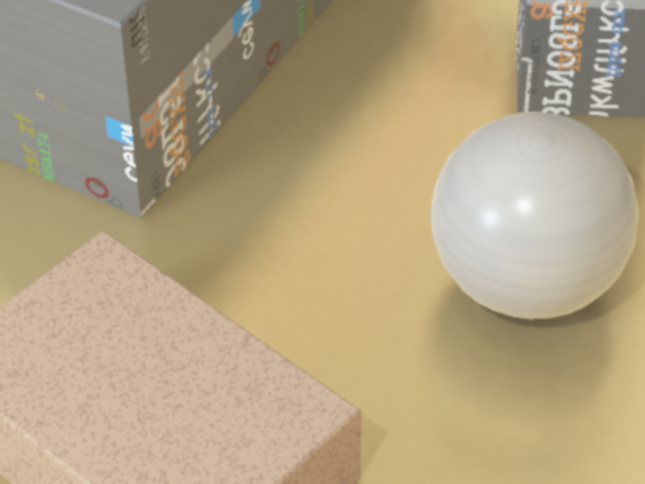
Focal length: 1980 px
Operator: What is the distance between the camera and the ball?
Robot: Approximately 51.5 cm.
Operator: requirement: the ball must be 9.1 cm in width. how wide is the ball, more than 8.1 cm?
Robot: No.
